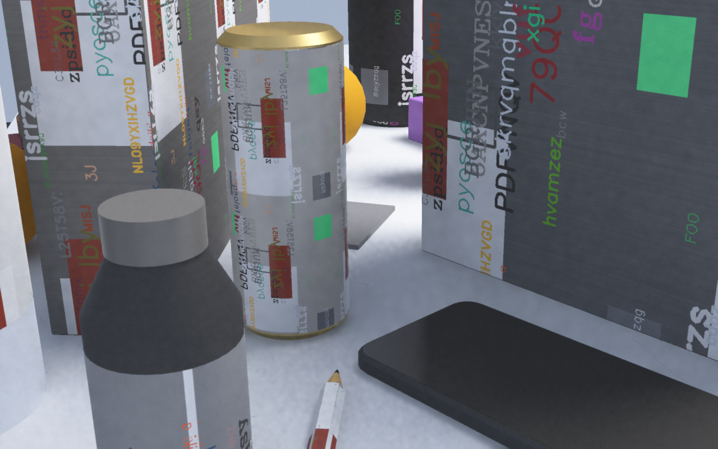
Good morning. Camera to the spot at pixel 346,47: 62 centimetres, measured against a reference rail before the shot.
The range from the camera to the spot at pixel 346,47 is 62 centimetres.
